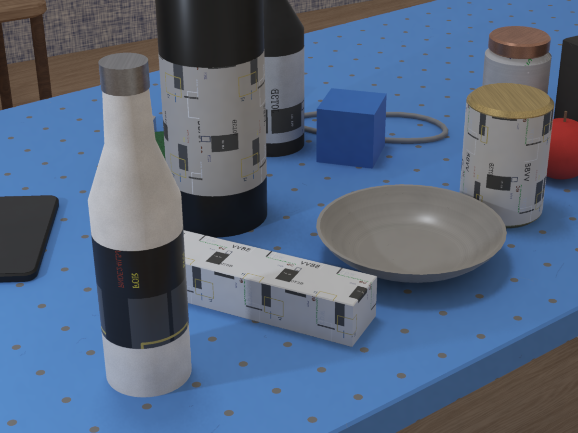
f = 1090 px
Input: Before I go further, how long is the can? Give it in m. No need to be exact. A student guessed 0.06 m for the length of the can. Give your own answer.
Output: 0.12 m
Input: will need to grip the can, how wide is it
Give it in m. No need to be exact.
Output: 0.07 m
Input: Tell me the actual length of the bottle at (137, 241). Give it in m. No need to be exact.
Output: 0.24 m
